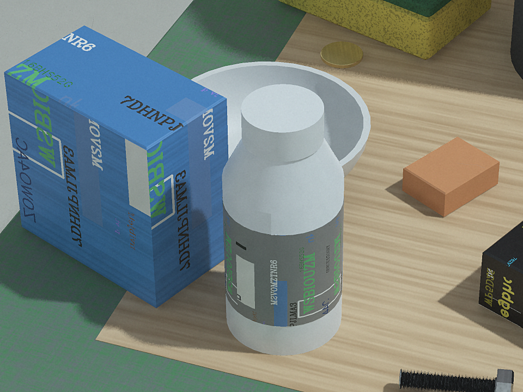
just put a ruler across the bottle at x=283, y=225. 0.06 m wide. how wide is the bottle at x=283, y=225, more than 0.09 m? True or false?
False.

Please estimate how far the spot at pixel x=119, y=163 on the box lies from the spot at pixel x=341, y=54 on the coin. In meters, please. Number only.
0.27

